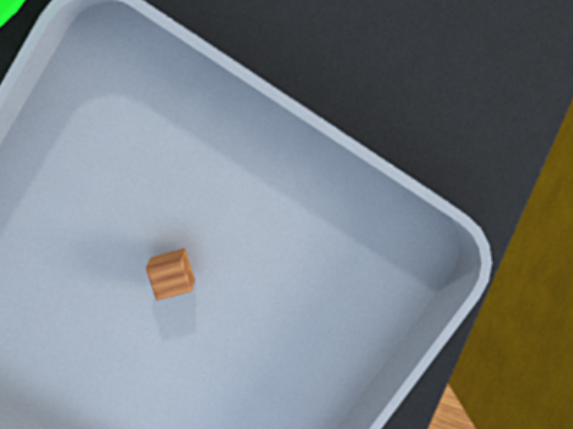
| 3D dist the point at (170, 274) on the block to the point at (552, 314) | 74 centimeters |
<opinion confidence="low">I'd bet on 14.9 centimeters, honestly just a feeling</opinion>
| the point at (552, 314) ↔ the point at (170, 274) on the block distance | 74 centimeters |
